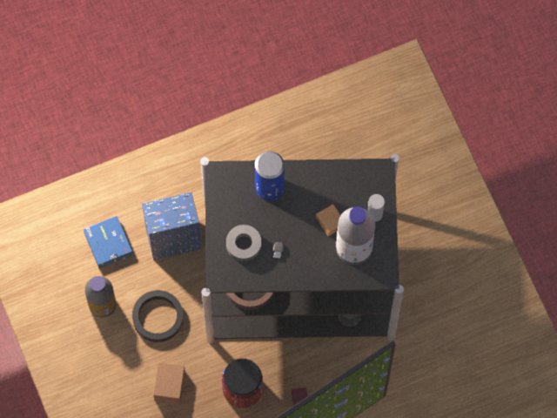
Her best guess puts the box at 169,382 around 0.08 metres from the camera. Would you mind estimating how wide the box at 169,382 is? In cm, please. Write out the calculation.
Distance ≈ 462.5 cm
Edges: (156, 380), (182, 384)
Size in the image = √((182 - 156)² + (384 - 380)²) = 26 px
Focal length ≈ 2390 px
Physical size = distance × size in the image / focal length = 462.5 × 26 / 2390 = 5.0 cm
